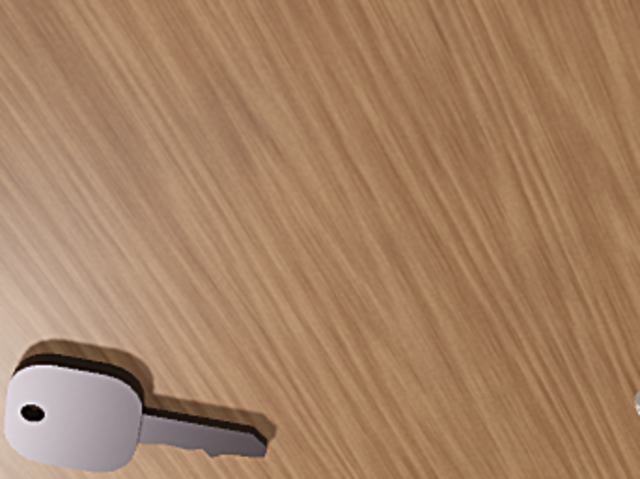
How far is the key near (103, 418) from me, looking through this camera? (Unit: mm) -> 180
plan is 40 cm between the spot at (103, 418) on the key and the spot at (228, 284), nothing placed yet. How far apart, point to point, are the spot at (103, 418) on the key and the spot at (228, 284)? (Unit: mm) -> 33
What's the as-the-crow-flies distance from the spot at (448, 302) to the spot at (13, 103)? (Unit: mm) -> 71
